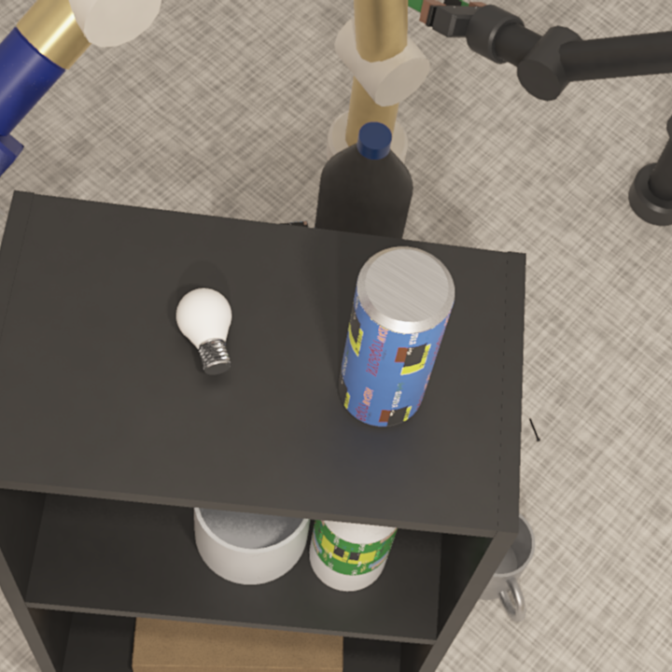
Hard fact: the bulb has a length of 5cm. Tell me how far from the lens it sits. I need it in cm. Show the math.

True size ≈ 5.0 cm (your figure)
Endpoints: (203, 288), (203, 368)
Size in the image = 368 - 288 = 80 px
Focal length ≈ 1350 px
Depth = focal length × true size / size in the image = 1350 × 5.0 / 80 = 84.4 cm
